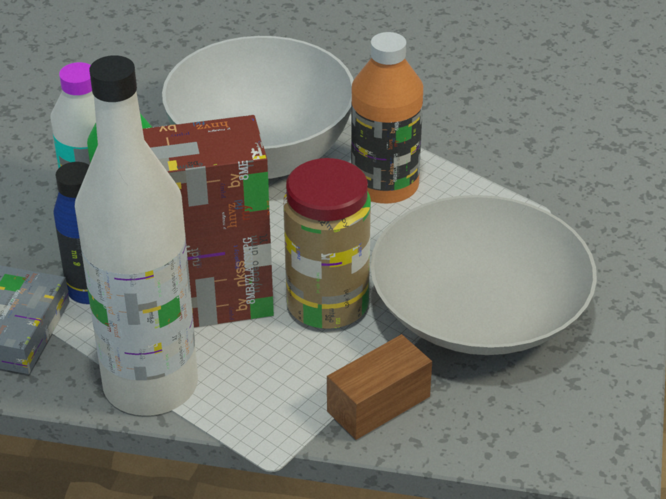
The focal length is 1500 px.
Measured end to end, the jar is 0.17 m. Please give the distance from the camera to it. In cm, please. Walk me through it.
Actual size = 17.0 cm (given)
Edge pixels: (326, 158), (326, 327)
Size in pixels = 327 - 158 = 169 px
Distance from the camera = focal length × actual size / size in pixels = 1500 × 17.0 / 169 = 150.9 cm
